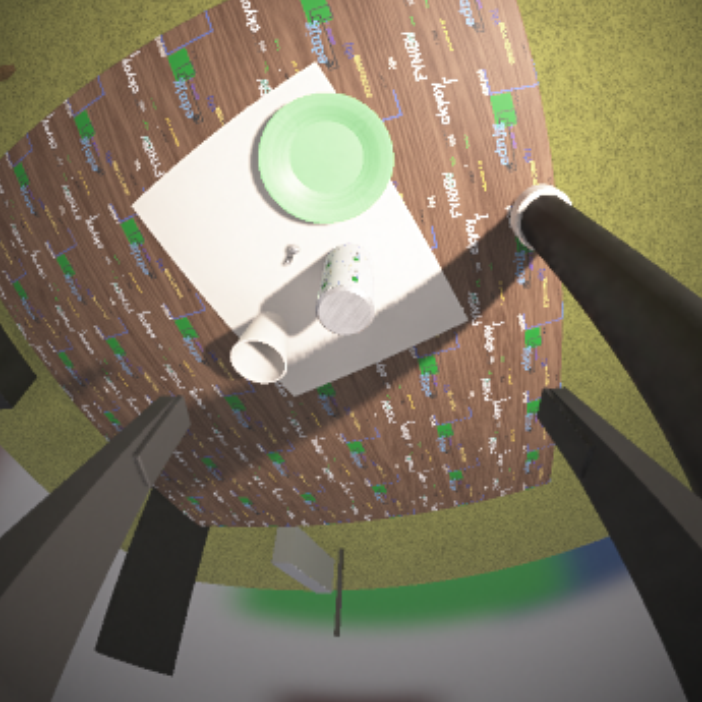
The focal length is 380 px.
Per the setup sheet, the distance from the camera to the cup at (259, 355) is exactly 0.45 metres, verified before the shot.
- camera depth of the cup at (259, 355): 0.45 metres
